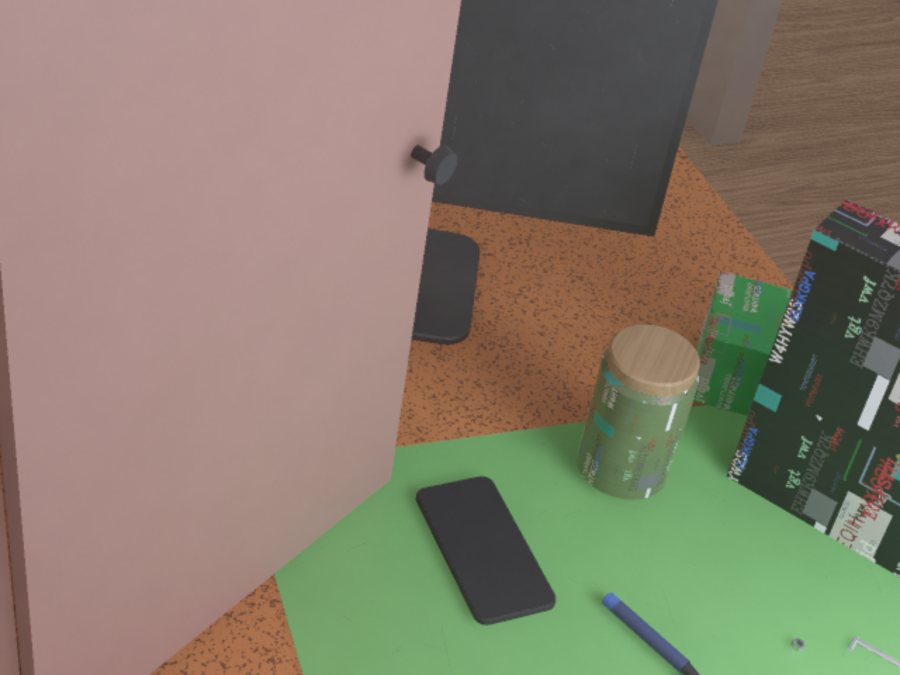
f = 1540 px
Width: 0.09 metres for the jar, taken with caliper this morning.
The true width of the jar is 0.09 metres.
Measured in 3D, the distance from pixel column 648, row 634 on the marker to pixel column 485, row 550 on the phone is 0.17 metres.
